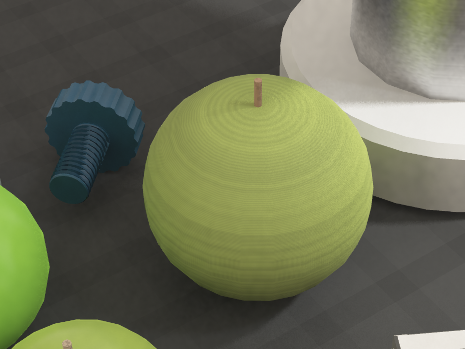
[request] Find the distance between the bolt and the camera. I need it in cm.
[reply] Along the camera's viewing axis, the bolt is 39.6 cm out.
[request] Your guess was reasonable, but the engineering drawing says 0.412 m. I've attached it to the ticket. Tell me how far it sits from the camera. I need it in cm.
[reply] In camera coordinates, the bolt has a depth of 41.2 cm.
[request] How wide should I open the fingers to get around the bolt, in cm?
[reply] In reality, the bolt is 3.8 cm wide.
